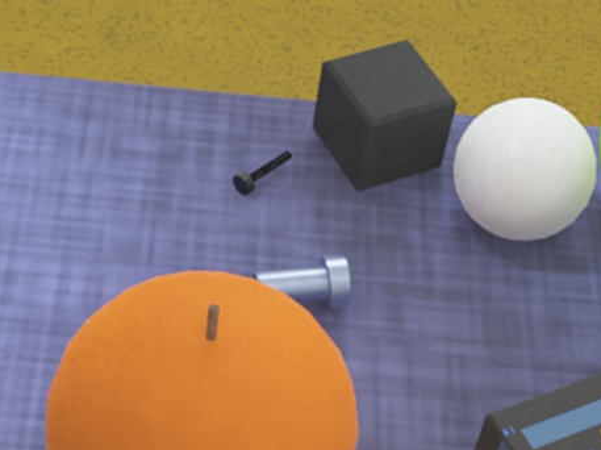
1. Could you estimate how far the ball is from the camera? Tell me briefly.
Depth: 43.5 cm.
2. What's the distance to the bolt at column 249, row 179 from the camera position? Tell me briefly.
The bolt at column 249, row 179 sits about 46.2 cm away.
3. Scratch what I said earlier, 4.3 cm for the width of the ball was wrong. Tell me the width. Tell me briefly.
Somewhere near 4.1 cm.
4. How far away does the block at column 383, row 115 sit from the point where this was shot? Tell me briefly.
45.1 cm.
